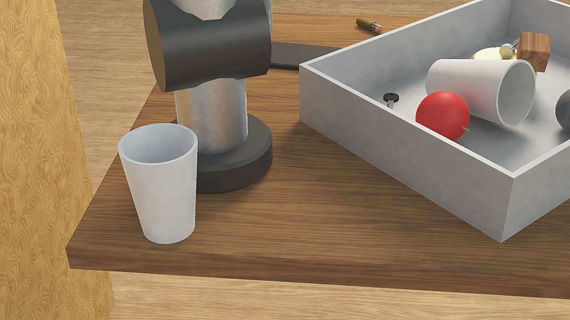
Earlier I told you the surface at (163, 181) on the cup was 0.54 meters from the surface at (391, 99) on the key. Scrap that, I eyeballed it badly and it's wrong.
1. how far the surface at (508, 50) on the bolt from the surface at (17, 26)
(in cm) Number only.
71.3
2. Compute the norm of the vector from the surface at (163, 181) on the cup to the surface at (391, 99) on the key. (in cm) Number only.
37.3
